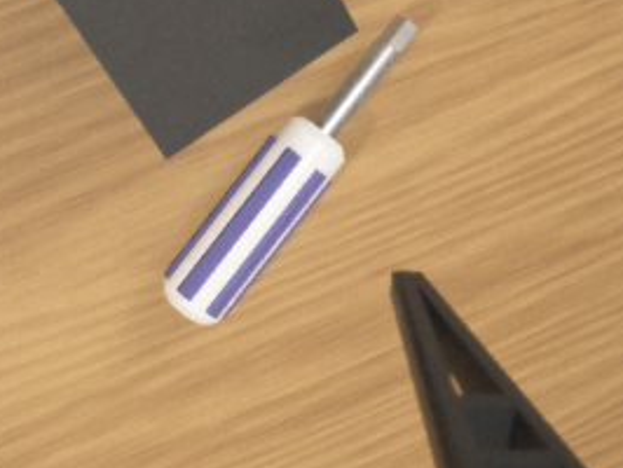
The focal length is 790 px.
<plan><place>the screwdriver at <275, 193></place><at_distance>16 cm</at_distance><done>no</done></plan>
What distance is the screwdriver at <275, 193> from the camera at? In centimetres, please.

23.6

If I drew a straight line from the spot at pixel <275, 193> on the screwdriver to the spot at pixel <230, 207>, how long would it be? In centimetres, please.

1.5

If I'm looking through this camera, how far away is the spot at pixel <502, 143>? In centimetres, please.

28.1

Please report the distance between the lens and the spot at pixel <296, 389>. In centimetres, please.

28.6

